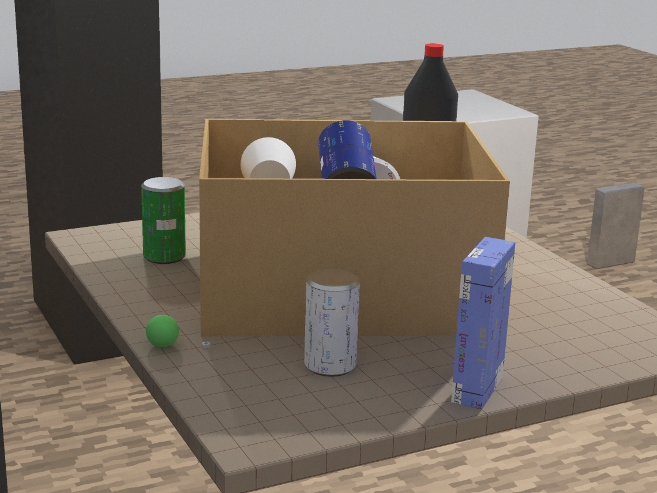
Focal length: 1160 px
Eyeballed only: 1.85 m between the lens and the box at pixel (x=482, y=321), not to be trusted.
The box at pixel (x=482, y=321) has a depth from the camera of 1.35 m.
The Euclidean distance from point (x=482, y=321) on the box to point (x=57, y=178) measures 1.89 m.
